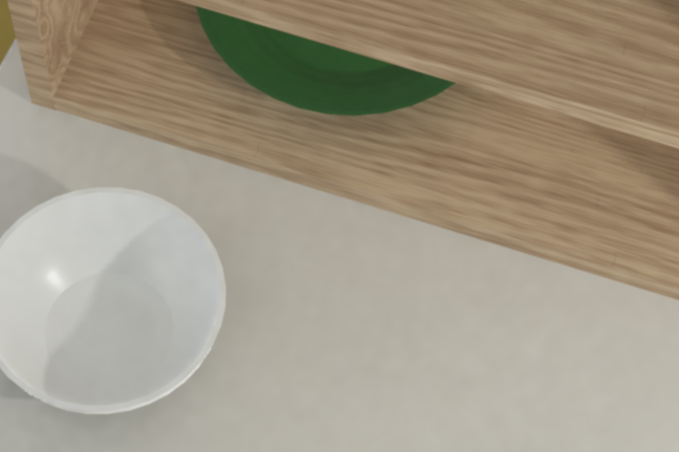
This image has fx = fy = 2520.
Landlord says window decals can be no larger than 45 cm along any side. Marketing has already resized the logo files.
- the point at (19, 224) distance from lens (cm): 128
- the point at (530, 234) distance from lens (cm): 131
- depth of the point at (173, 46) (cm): 137
